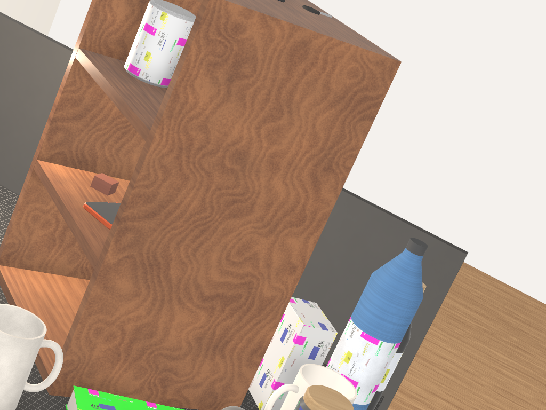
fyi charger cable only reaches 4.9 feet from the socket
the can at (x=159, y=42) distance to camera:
5 feet
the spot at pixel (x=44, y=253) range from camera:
5.6 feet
